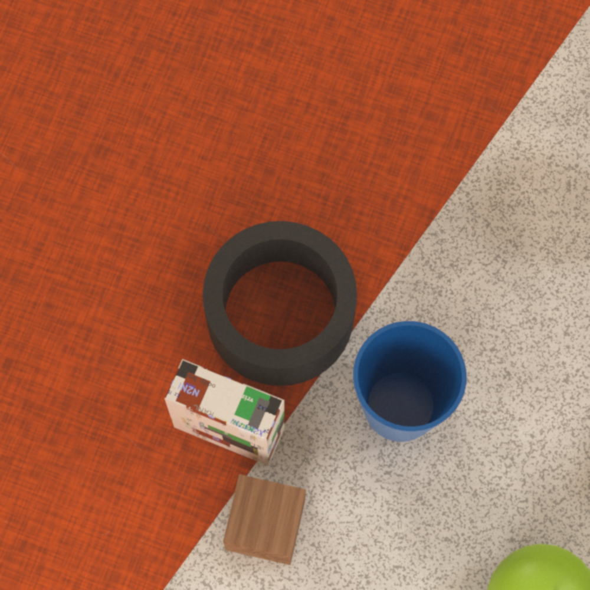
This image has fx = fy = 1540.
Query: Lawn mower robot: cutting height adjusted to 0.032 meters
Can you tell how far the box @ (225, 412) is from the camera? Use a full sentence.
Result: The camera sees the box @ (225, 412) at a depth of 0.954 meters.
